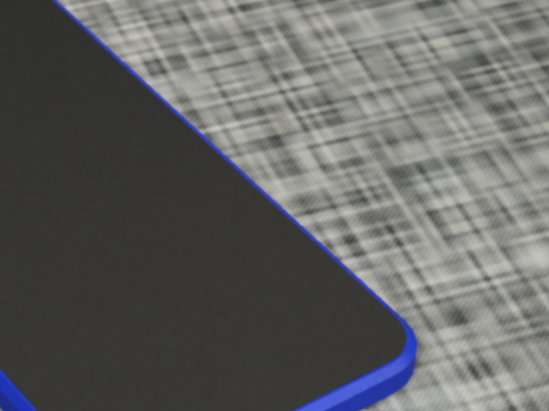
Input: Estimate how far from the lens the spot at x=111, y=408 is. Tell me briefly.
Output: 47.3 centimeters, roughly.
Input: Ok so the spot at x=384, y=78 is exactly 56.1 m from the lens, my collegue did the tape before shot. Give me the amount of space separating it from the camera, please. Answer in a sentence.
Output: It looks closer to 56.1 centimeters, so I'd double-check that 56.1 m.
